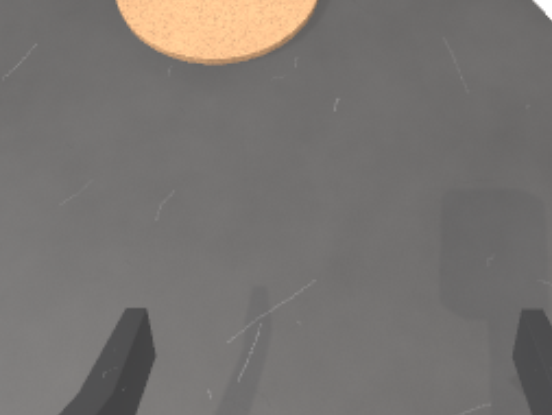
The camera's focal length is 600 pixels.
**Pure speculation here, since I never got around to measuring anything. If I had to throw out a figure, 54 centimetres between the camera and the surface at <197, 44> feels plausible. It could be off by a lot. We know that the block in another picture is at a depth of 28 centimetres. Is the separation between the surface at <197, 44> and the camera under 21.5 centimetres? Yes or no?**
no

